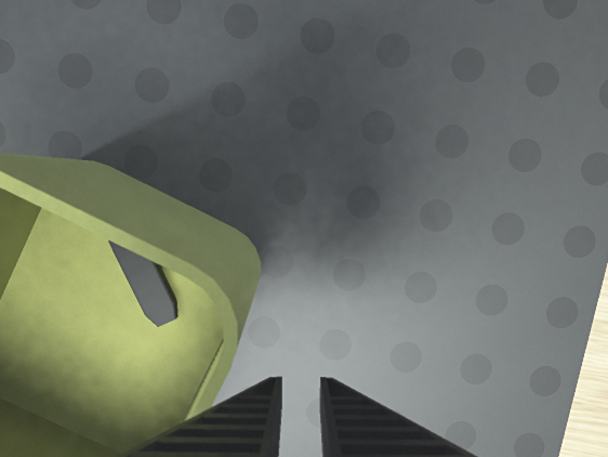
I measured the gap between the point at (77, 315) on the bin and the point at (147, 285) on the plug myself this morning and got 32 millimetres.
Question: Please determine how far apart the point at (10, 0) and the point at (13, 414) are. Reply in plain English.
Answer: It comes to 151 millimetres.

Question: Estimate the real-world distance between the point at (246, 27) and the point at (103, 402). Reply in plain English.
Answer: It comes to 151 millimetres.

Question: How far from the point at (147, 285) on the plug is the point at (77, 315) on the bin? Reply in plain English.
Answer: Straight line: 32 millimetres.

